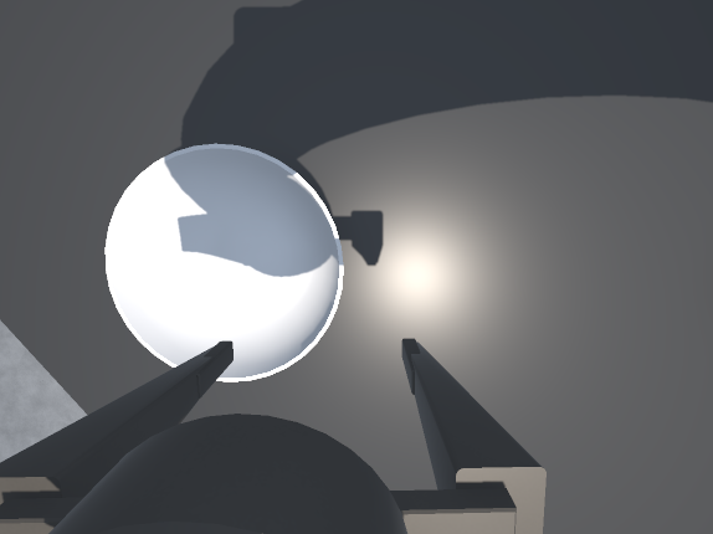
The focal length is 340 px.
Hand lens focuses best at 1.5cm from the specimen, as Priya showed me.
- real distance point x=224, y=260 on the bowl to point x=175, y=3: 21.6cm
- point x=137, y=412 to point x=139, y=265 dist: 20.4cm
